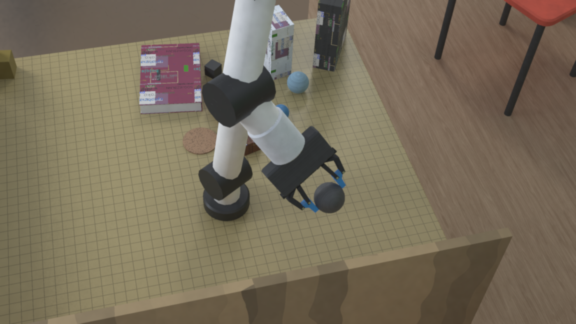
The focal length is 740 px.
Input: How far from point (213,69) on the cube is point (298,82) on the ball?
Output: roughly 0.7 ft
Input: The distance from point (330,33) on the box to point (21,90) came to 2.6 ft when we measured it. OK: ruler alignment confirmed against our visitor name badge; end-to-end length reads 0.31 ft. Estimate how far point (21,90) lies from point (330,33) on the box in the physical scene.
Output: 2.6 ft
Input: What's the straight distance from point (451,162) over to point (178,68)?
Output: roughly 3.7 ft
